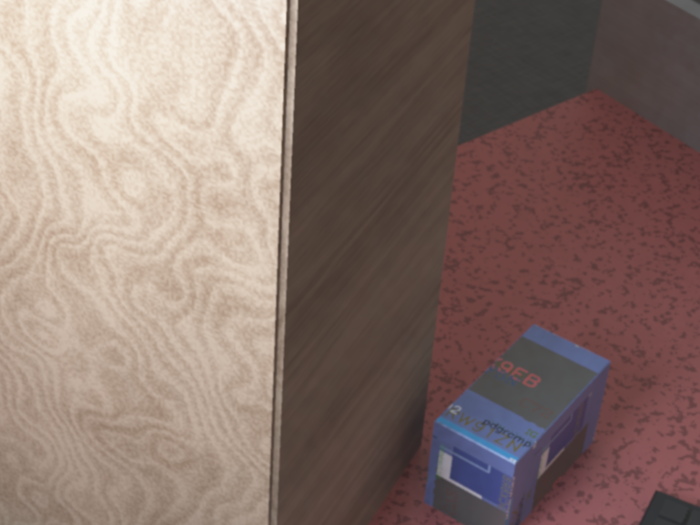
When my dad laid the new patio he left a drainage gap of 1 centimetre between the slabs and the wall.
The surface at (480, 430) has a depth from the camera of 99.6 centimetres.
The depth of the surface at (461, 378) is 115 centimetres.
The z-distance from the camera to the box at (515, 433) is 99.6 centimetres.
